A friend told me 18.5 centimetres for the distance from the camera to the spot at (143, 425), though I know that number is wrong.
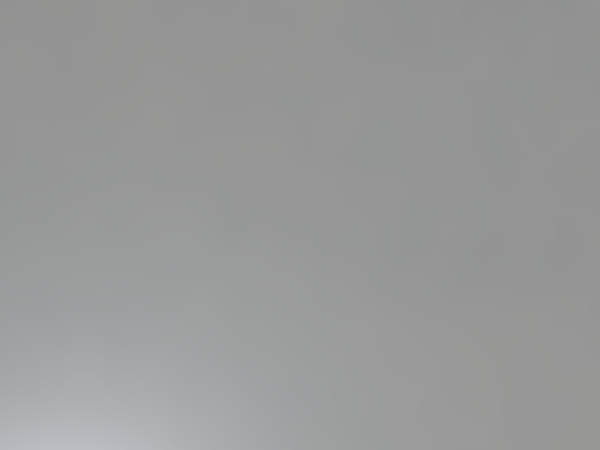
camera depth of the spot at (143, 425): 20.5 centimetres
